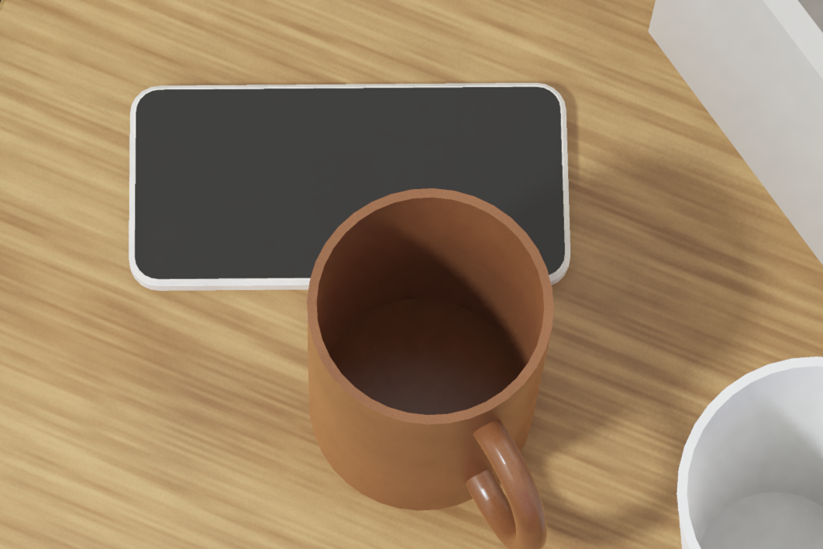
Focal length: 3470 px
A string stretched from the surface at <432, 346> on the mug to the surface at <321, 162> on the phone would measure 8 cm.
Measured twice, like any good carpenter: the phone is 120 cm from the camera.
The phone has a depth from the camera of 120 cm.
